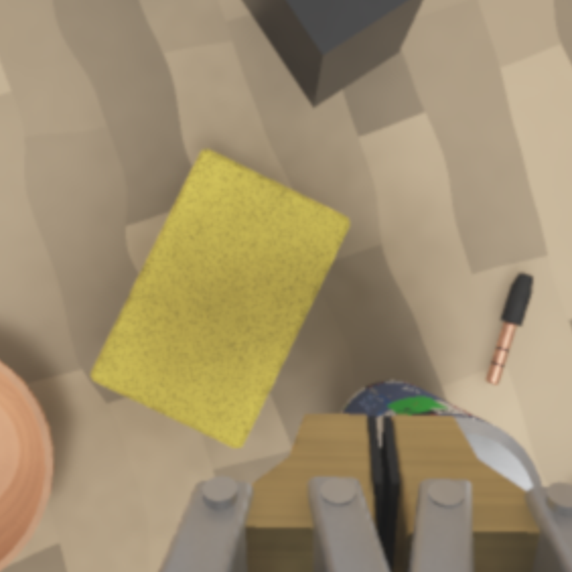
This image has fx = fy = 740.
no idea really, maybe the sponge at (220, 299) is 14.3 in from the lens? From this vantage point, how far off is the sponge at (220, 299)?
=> 12.4 in
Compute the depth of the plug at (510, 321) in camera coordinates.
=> 13.4 in
